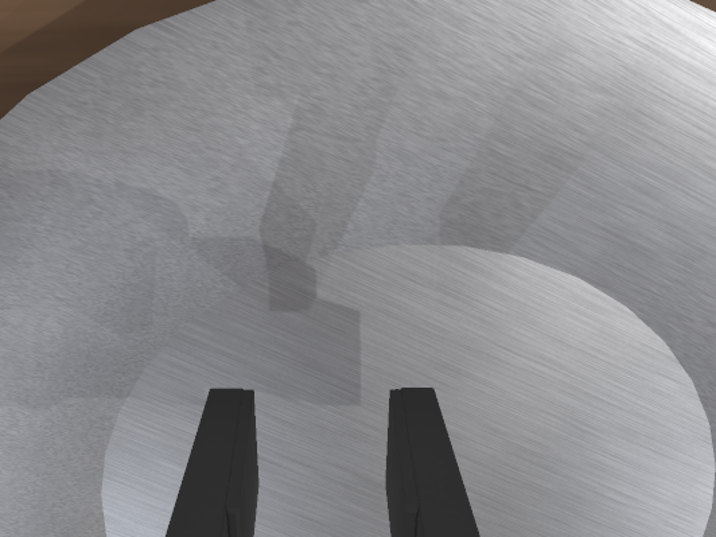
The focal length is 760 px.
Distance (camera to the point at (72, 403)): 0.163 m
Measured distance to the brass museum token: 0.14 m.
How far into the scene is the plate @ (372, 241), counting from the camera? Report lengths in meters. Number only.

0.153

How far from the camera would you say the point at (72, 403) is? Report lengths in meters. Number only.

0.163

